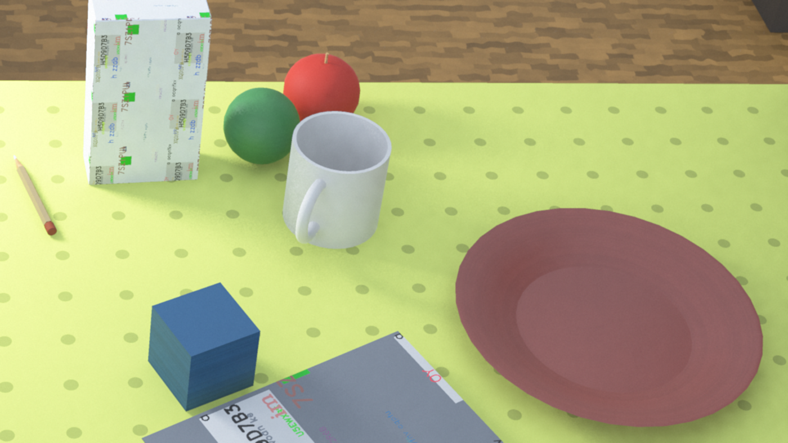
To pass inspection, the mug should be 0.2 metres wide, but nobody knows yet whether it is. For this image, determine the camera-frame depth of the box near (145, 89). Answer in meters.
1.43 metres.
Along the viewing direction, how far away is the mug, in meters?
1.43 metres.
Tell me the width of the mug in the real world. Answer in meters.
0.08 metres.
